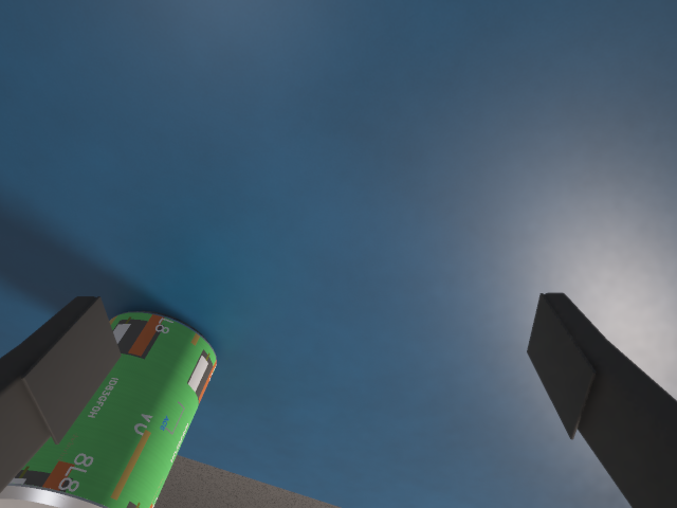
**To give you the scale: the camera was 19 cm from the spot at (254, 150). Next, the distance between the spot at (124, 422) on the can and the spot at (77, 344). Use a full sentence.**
The segment joining the spot at (124, 422) on the can and the spot at (77, 344) has a length of 15.1 cm.

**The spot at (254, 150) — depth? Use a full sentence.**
The distance from the camera to the spot at (254, 150) is 19 cm.

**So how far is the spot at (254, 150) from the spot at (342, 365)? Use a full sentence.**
Measured point to point, the spot at (254, 150) and the spot at (342, 365) are 16 cm apart.

